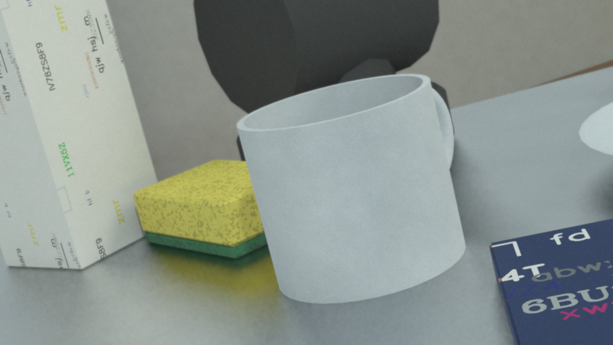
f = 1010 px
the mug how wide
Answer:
About 8.4 cm across.
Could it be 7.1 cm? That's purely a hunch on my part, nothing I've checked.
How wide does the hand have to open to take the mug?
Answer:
Around 8.4 cm, I'd say.
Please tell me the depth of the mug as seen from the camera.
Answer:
Estimated at 40.4 cm.
